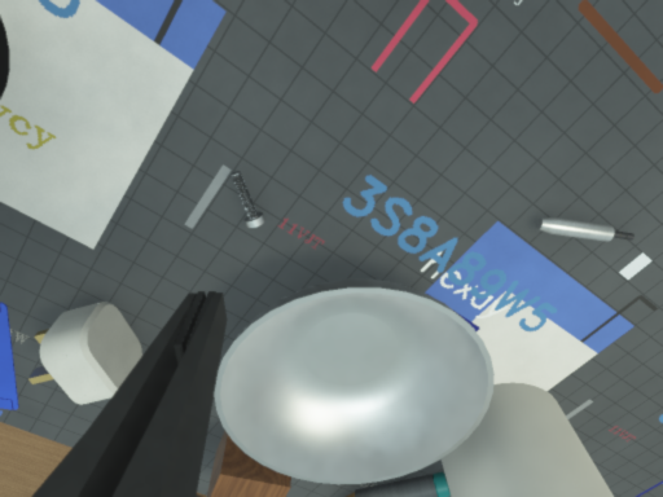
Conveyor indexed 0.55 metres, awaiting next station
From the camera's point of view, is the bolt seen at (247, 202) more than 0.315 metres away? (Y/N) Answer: N
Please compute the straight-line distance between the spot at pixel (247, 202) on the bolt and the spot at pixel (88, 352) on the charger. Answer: Approximately 0.104 metres
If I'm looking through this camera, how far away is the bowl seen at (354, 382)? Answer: Approximately 0.273 metres
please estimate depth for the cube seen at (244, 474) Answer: Approximately 0.257 metres
